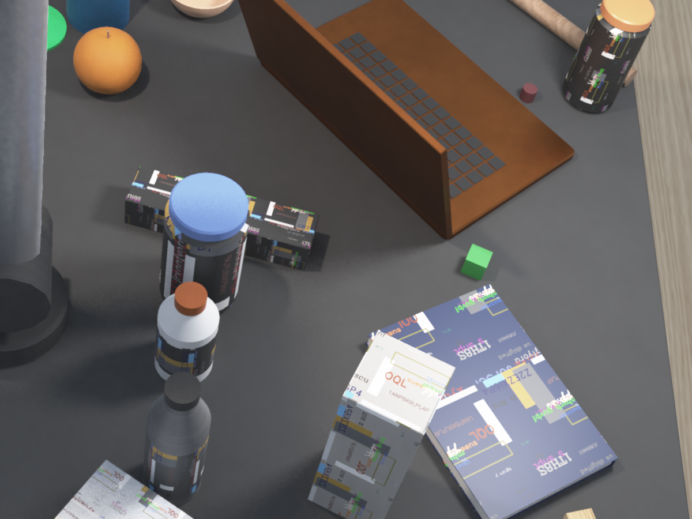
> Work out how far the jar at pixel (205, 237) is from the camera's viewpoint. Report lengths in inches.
43.1 inches
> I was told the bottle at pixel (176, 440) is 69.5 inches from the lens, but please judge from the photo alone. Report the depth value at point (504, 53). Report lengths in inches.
60.1 inches
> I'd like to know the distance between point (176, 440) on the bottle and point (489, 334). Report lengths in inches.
15.5 inches
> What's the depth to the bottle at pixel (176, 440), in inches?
38.7 inches
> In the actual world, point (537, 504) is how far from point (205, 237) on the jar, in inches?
16.3 inches
